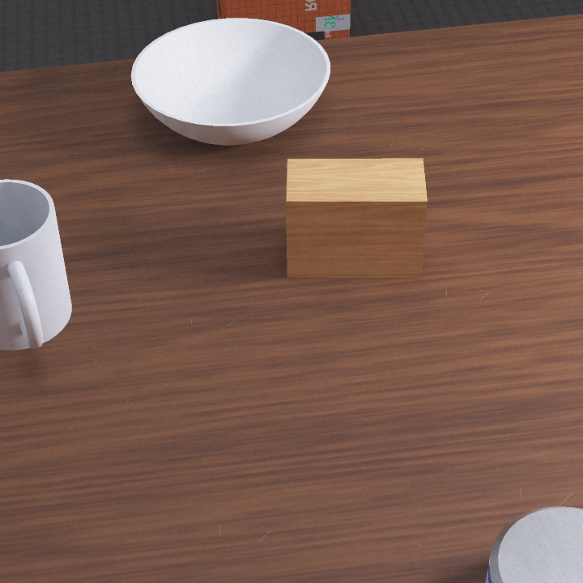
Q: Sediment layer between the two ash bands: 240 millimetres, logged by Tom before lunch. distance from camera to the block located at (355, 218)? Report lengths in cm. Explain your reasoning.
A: Actual span ≈ 9.2 cm
Edges: (286, 218), (425, 218)
Span in pixels = 425 − 286 = 139 px
Focal length ≈ 1240 px
Depth = focal length × actual span / span in pixels = 1240 × 9.2 / 139 = 82.1 cm
